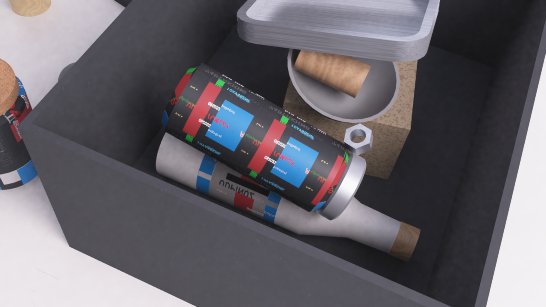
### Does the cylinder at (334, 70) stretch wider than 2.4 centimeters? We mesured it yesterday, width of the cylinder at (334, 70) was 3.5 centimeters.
yes

